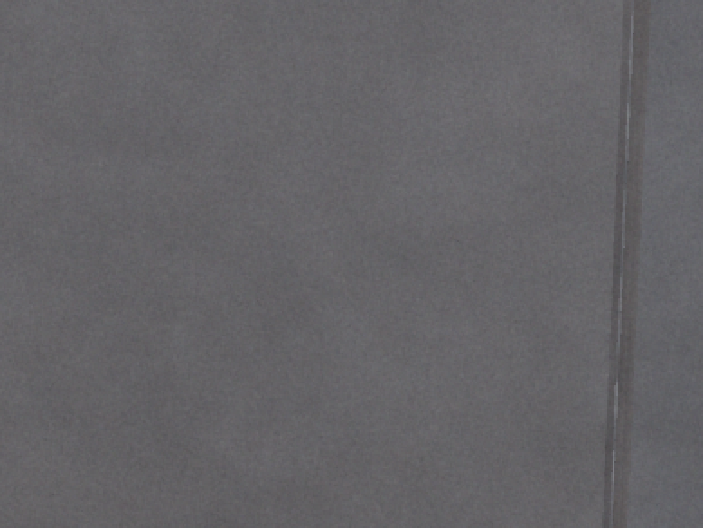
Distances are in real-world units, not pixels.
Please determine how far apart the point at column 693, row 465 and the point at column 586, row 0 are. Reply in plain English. Just about 14.2cm.
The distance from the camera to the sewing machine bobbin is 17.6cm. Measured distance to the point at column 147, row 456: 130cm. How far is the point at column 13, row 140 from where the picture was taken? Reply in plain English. That's 123.8cm.
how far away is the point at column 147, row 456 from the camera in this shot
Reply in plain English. It's 130cm away.
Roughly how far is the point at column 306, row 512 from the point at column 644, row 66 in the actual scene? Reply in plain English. I get 18.7cm.
